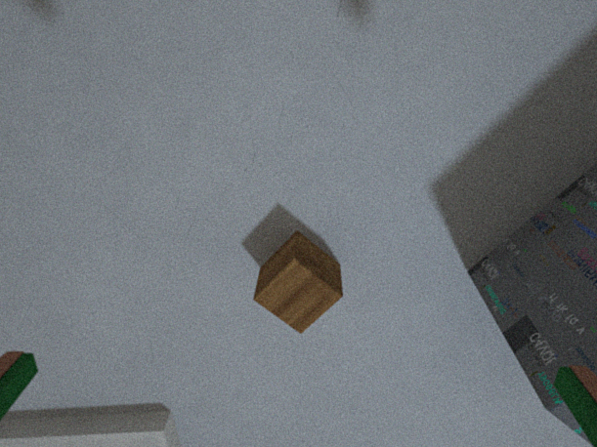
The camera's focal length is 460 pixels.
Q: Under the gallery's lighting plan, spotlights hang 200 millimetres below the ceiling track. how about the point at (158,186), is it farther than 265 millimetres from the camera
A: No.
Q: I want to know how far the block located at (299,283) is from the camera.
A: 200 millimetres.
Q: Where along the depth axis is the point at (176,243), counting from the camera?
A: 226 millimetres.
